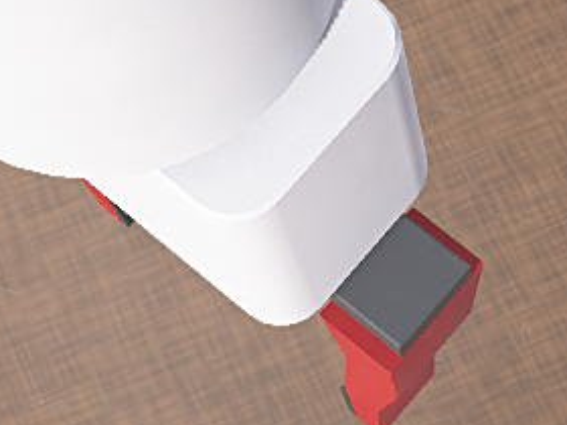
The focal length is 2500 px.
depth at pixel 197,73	28.9 cm
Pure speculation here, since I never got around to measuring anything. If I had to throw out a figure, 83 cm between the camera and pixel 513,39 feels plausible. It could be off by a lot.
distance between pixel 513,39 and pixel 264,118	150.8 cm
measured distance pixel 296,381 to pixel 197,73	141.3 cm
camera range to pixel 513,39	180.9 cm
